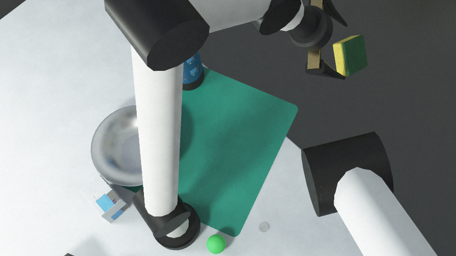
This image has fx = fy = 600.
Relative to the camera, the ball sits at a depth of 48 inches.
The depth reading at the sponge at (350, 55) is 42.6 inches.
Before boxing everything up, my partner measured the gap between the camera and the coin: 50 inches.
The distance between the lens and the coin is 50 inches.
